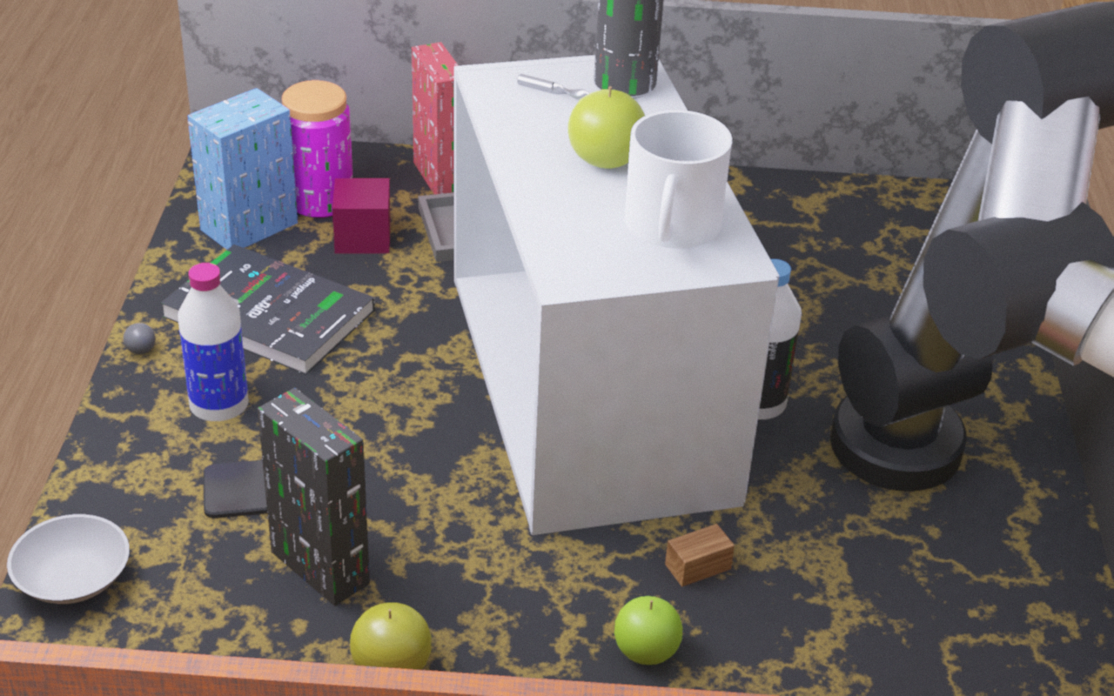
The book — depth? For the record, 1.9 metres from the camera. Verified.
1.9 metres
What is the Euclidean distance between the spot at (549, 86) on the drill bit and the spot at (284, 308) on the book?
0.4 metres
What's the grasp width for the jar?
0.07 metres
